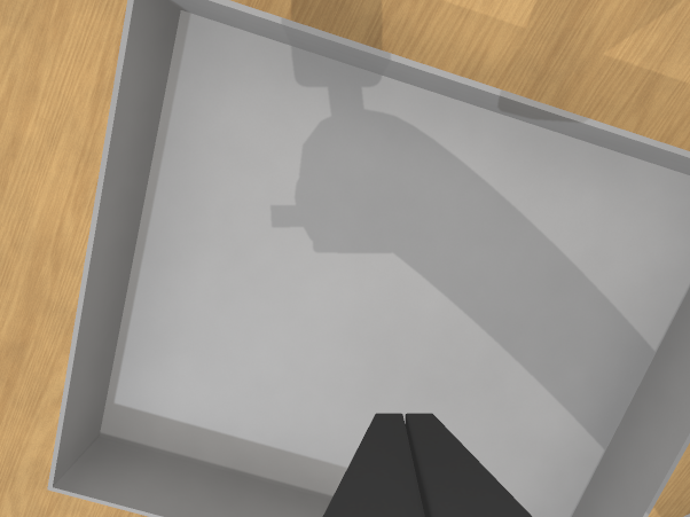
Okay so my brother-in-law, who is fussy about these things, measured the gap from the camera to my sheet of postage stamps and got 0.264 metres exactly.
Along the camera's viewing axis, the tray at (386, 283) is 0.226 metres out.
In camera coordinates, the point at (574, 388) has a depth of 0.236 metres.
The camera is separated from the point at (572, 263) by 0.219 metres.
